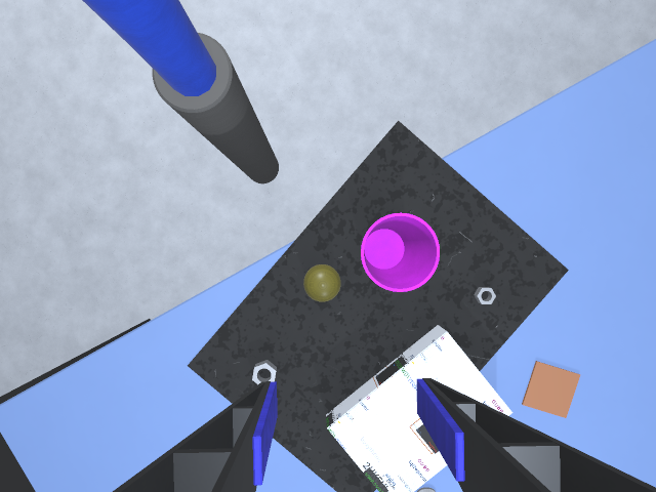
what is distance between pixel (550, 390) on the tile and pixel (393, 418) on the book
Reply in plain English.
From pixel (550, 390) on the tile to pixel (393, 418) on the book it is 19.9 centimetres.
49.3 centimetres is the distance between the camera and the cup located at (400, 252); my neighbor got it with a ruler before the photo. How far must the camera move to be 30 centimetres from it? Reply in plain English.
That would be 19.3 centimetres.
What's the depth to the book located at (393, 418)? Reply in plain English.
Seen from the camera, the book located at (393, 418) lies at a depth of 46.8 centimetres.
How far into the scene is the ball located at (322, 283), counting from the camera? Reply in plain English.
The distance from the camera to the ball located at (322, 283) is 45.2 centimetres.
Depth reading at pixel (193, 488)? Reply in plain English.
Pixel (193, 488) sits 9.2 centimetres from the camera.
